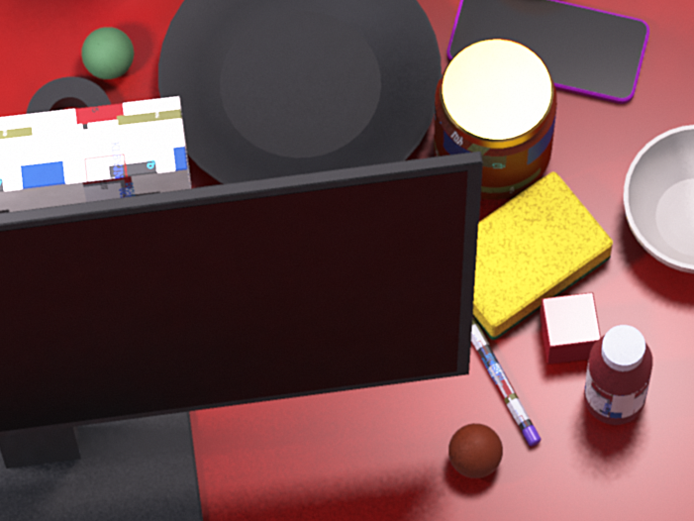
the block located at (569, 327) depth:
262 cm
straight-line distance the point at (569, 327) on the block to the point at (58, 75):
44 cm
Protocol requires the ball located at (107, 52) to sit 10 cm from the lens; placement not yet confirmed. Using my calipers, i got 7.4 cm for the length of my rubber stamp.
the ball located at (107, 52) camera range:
270 cm
